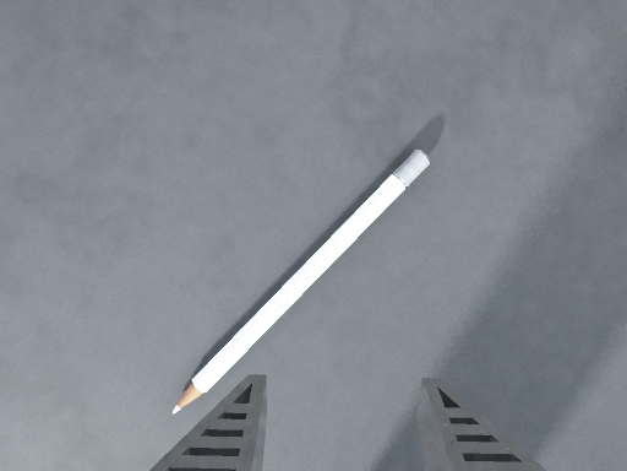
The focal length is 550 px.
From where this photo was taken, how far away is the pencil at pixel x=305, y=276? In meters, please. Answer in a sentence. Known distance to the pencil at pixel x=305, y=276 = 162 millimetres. The pencil at pixel x=305, y=276 is at a depth of 0.162 metres.
